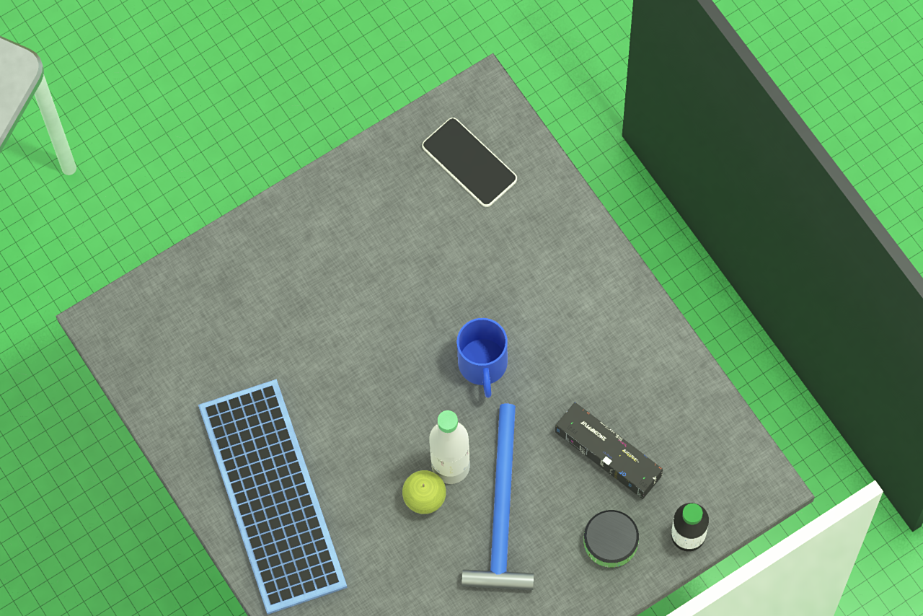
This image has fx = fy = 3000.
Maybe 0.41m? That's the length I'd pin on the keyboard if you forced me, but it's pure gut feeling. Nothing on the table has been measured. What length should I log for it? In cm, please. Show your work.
Depth ≈ 468.6 cm
Edge pixels: (237, 391), (307, 600)
Apparent span = √((307 − 237)² + (600 − 391)²) = 220 px
Actual span = depth × apparent span ÷ focal length = 468.6 × 220 ÷ 3000 = 34.4 cm
